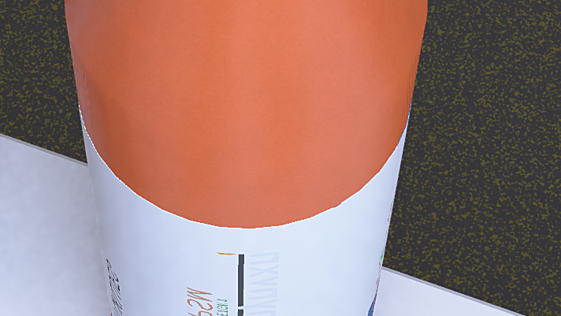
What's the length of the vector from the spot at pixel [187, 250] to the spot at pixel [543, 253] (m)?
1.032
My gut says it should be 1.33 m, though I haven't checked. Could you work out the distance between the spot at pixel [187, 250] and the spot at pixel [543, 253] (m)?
1.032
